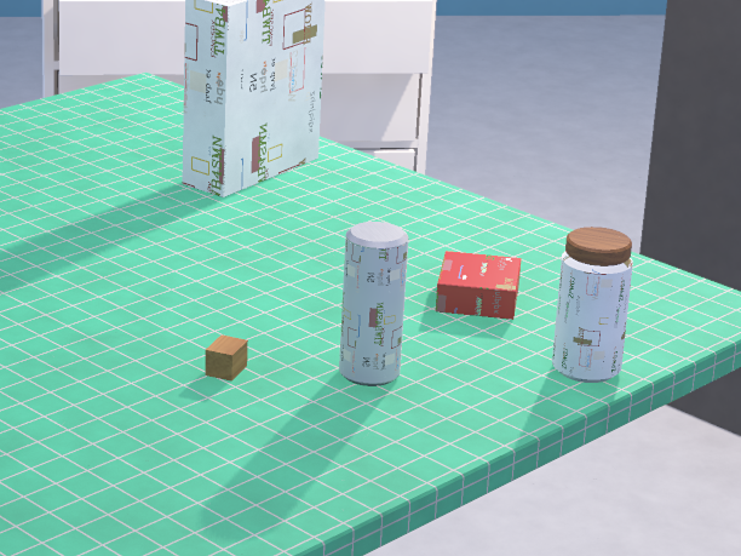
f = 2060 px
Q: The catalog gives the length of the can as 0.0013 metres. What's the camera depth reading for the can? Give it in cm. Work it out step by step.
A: 0.0013 metres can't be right, so I'll go by the picture.
Actual size ≈ 14.0 cm
Edge pixels: (369, 386), (377, 222)
Size in the image = √((377 - 369)² + (386 - 222)²) = 164 px
Depth = focal length × actual size / size in the image = 2060 × 14.0 / 164 = 175.9 cm
